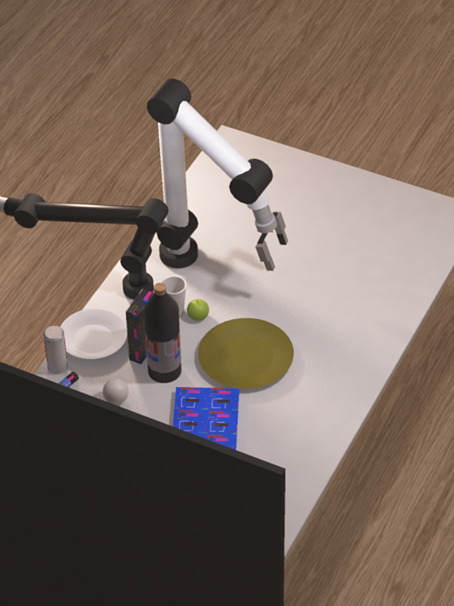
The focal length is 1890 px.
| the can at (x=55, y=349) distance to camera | 4.84 m. |
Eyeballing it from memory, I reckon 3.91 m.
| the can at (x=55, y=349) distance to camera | 4.84 m. |
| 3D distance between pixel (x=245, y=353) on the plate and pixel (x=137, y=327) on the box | 0.31 m. |
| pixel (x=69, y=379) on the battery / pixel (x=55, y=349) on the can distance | 0.09 m. |
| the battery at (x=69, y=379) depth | 4.86 m. |
